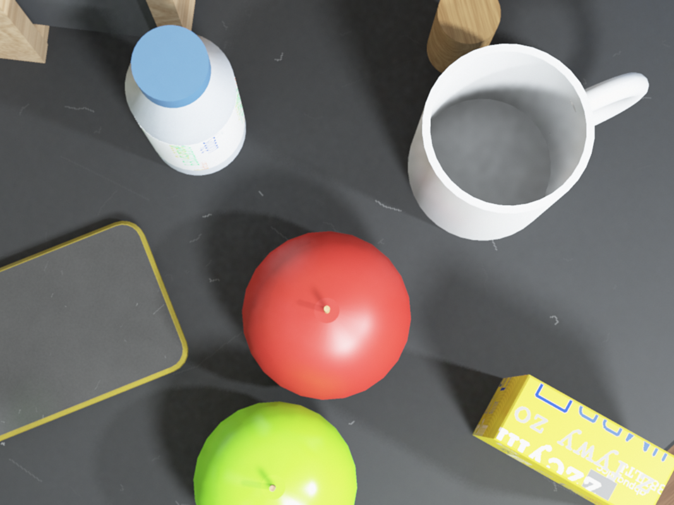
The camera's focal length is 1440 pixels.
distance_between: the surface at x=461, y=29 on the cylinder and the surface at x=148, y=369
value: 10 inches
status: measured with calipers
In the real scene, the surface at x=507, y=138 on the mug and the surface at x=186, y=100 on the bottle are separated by 8.9 inches, point to point.
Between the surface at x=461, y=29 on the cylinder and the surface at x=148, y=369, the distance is 10 inches.
